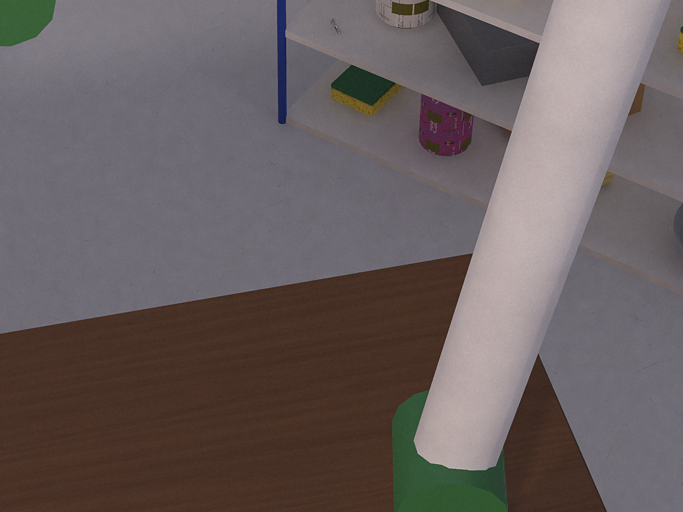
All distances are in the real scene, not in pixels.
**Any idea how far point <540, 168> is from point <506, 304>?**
Around 0.084 meters

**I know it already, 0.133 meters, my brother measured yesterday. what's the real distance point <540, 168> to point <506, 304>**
0.133 meters

